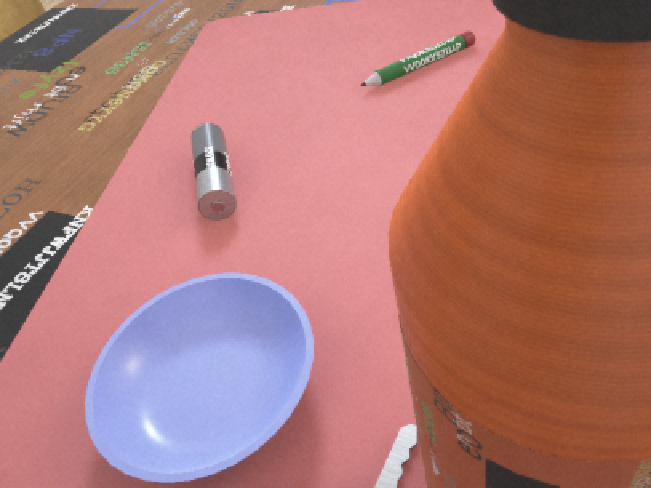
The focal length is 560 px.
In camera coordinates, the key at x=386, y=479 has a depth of 194 mm.
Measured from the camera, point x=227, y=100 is 400 mm away.
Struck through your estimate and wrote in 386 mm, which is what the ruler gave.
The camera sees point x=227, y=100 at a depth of 386 mm.
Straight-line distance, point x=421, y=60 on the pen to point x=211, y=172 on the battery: 161 mm.
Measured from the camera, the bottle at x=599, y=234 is 64 mm away.
